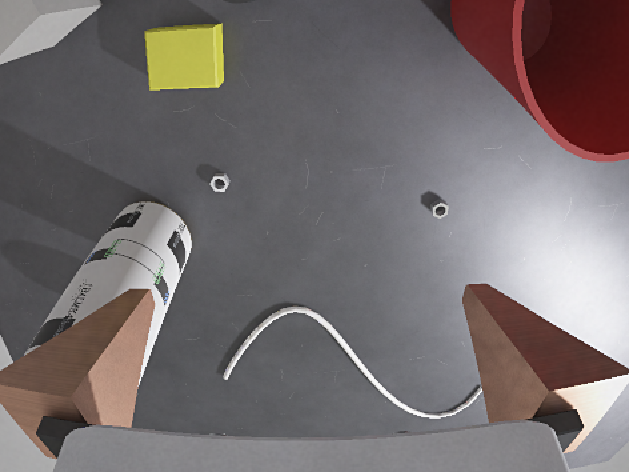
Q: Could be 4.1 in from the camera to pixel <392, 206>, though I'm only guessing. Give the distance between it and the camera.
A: 9.9 in
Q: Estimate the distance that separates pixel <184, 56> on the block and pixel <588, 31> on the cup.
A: 7.9 in
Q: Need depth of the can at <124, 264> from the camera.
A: 7.6 in
